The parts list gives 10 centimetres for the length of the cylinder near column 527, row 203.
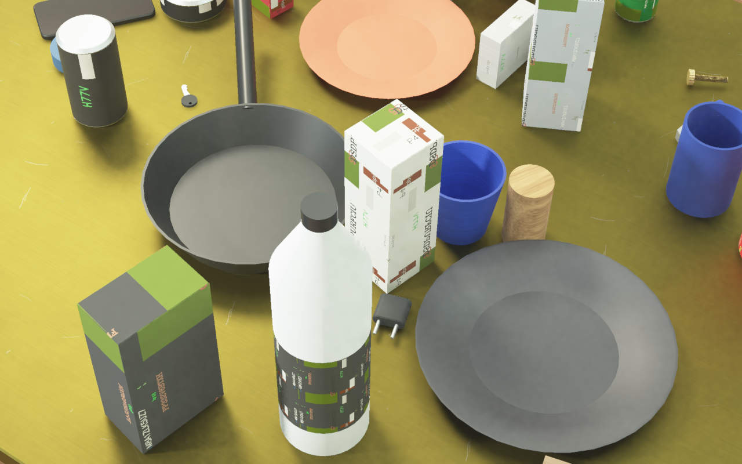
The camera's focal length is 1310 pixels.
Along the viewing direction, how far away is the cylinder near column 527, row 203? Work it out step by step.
Real span ≈ 10.0 cm (as stated)
Opposite edges: (523, 239), (534, 164)
Span in the image = √((534 - 523)² + (239 - 164)²) = 76 px
Distance = focal length × real span / span in the image = 1310 × 10.0 / 76 = 172.4 cm
